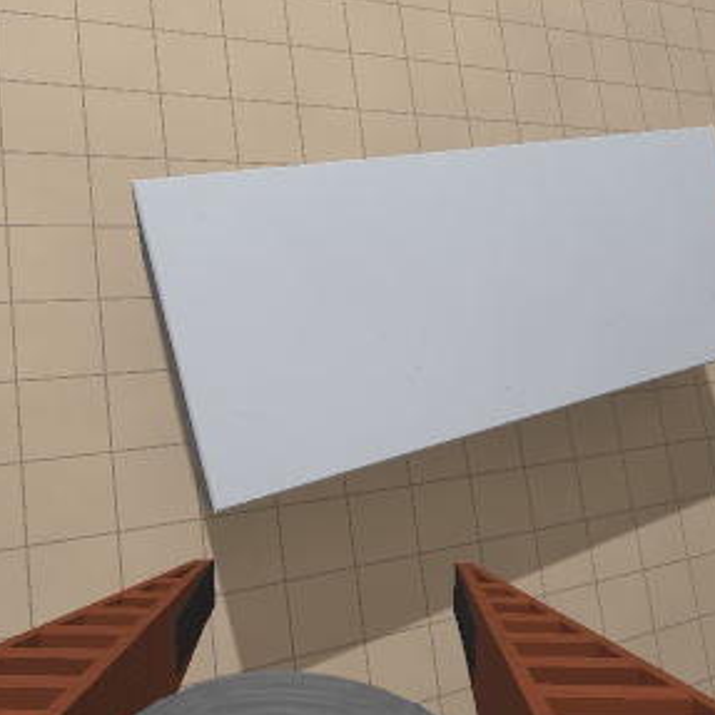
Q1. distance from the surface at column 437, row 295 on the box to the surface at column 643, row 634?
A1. I get 18 cm.

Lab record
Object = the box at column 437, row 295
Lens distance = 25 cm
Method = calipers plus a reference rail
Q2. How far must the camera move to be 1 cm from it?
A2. Going by the figure you gave, it's 24 cm.

